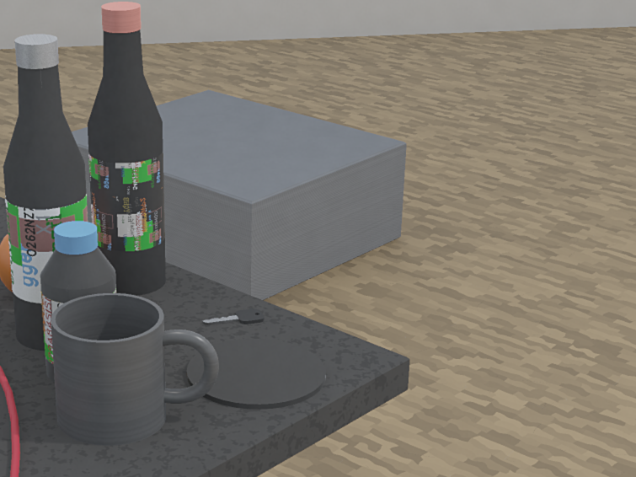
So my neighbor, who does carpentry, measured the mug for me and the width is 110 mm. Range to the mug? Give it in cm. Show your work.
Actual size ≈ 11.0 cm, as given
Edges: (54, 372), (218, 362)
Apparent size = √((218 - 54)² + (372 - 362)²) = 164 px
Focal length ≈ 1350 px
Depth = focal length × actual size / apparent size = 1350 × 11.0 / 164 = 90.5 cm
